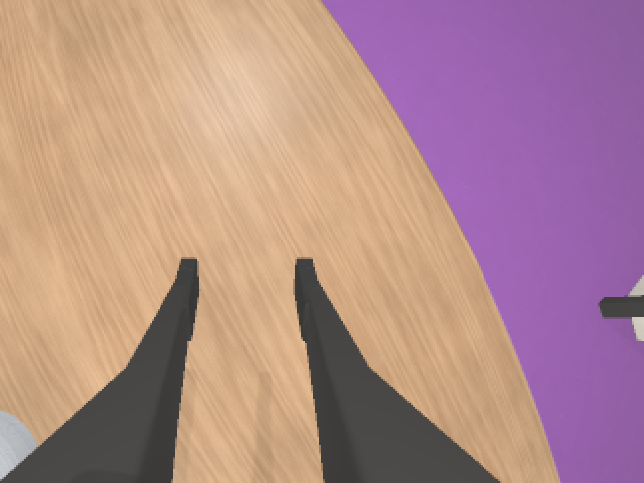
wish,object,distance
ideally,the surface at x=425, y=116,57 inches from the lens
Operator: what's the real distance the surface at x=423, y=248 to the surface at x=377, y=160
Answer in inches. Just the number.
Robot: 2.1
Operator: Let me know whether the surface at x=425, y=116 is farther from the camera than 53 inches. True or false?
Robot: False
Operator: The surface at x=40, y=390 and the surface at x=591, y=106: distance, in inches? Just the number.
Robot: 66.8
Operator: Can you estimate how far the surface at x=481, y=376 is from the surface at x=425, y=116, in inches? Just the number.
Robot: 38.5
